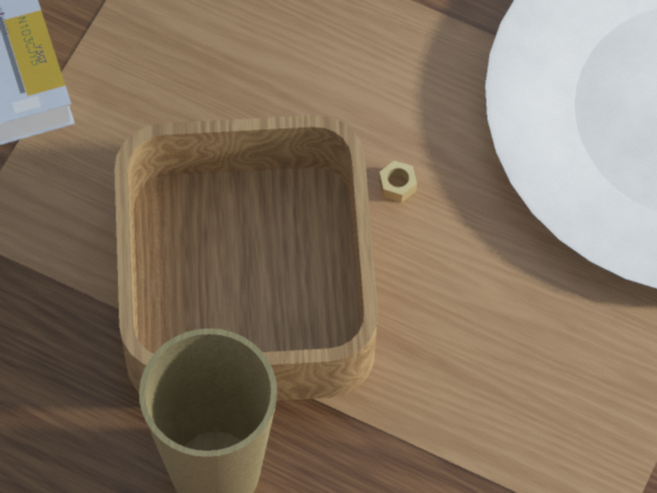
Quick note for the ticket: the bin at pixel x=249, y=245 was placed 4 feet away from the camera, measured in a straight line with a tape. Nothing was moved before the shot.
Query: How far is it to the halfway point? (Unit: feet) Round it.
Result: 2 feet
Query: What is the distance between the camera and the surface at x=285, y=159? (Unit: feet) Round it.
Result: 4 feet
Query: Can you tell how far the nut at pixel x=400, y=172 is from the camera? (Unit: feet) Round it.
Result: 4 feet
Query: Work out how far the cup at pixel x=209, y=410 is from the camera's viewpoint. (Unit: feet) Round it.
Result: 4 feet
